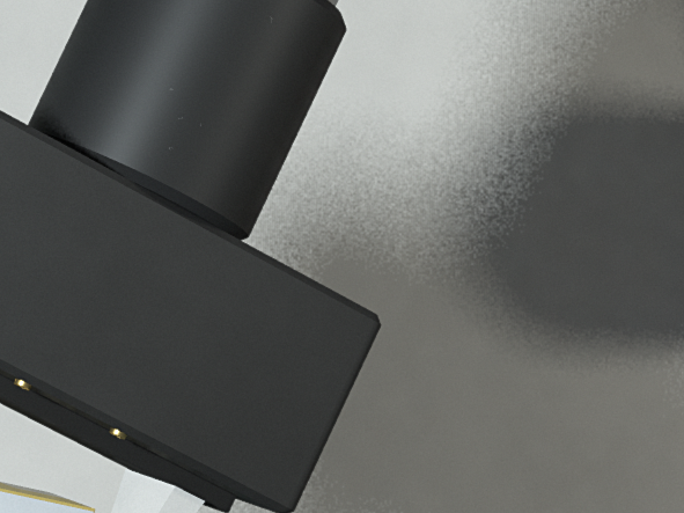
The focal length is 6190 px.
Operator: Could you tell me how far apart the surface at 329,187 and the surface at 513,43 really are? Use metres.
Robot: ~0.08 m
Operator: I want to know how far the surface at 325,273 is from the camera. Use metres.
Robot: ~2.08 m
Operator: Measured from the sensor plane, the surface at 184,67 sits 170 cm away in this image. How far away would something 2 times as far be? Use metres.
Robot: 3.4 m
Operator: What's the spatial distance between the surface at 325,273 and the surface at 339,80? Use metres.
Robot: ~0.06 m
